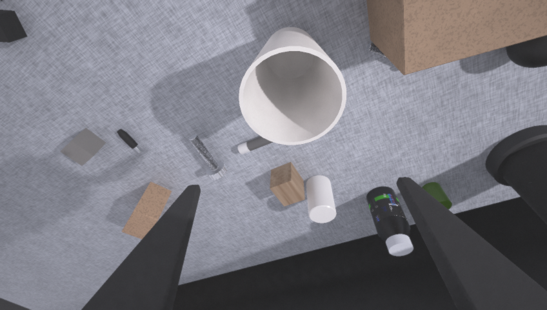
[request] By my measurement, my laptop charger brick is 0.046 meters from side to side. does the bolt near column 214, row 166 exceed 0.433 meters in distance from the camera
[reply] no
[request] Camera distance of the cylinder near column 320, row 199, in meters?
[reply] 0.344 meters
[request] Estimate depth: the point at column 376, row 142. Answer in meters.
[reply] 0.342 meters
